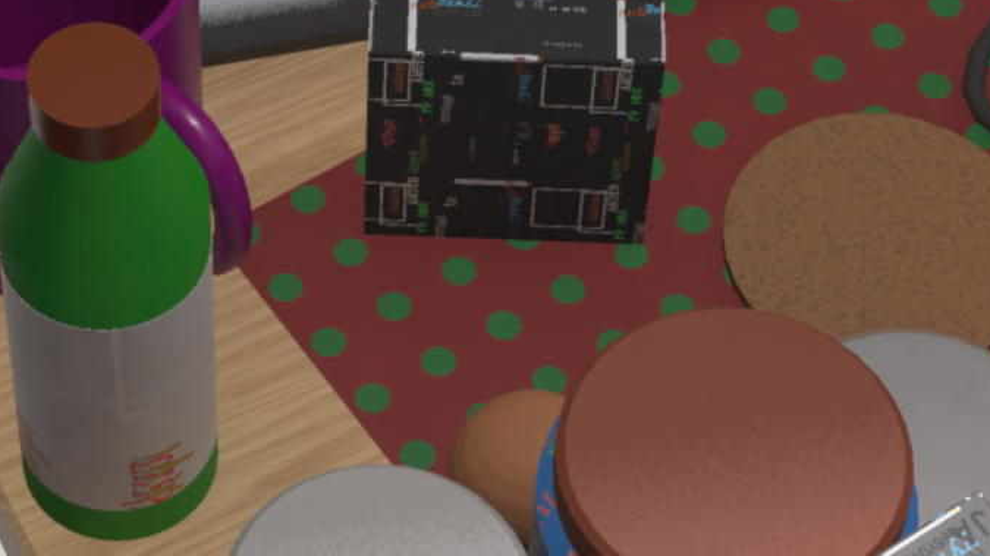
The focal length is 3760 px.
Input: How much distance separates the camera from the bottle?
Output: 86.9 centimetres
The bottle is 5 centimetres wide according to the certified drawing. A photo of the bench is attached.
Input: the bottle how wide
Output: 5 centimetres
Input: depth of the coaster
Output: 102.2 centimetres
